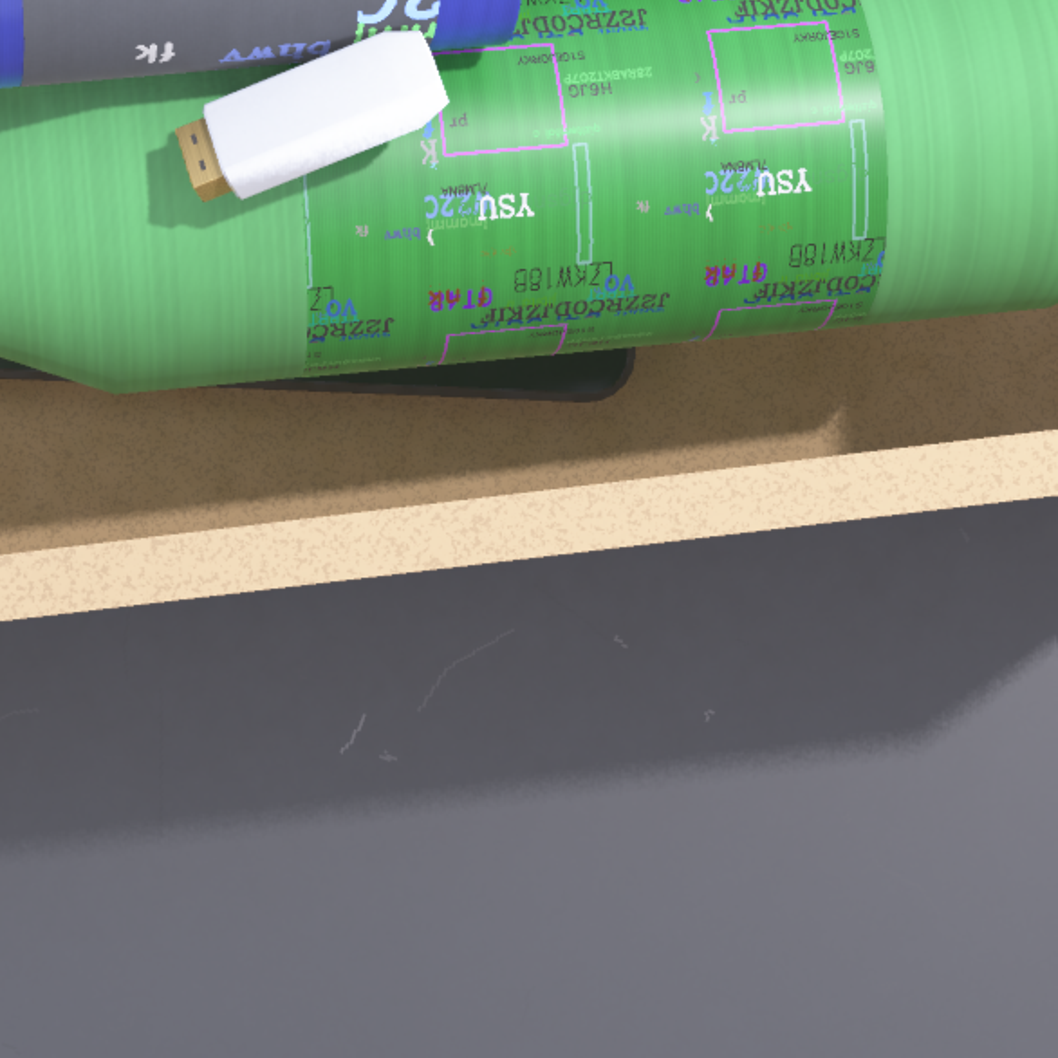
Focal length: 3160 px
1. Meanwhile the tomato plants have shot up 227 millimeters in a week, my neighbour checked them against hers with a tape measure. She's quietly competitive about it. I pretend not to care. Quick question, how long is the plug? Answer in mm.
47
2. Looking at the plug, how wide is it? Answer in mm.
18
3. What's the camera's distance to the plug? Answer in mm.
554
